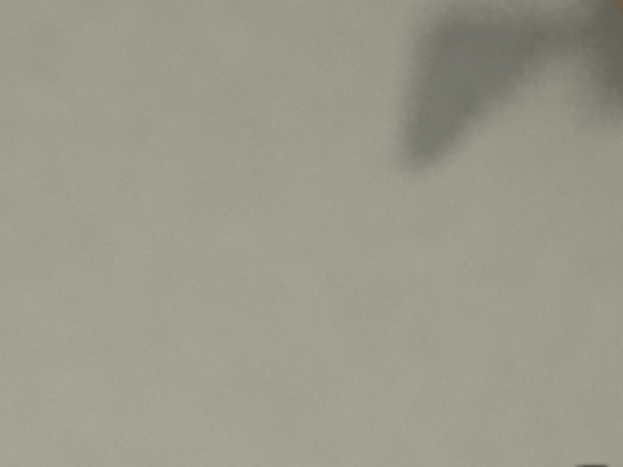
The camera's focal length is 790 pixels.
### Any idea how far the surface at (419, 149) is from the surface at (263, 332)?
85 mm

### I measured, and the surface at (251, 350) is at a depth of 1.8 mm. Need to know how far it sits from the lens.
Roughly 283 mm. The 1.8 mm figure must have the wrong number or unit.

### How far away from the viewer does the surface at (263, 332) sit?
282 mm

